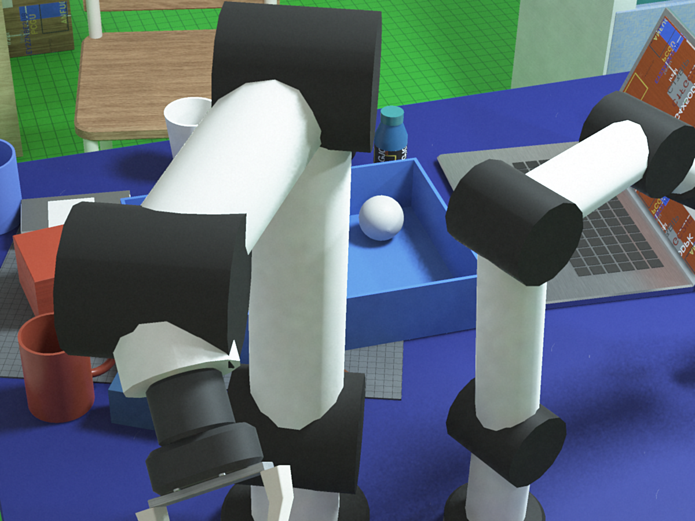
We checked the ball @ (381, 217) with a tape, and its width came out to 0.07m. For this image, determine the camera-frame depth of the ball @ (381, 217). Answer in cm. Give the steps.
Actual size ≈ 7.0 cm (from the question)
Edge pixels: (358, 218), (403, 218)
Apparent size = 403 - 358 = 45 px
Focal length ≈ 1340 px
Depth = focal length × actual size / apparent size = 1340 × 7.0 / 45 = 208.4 cm
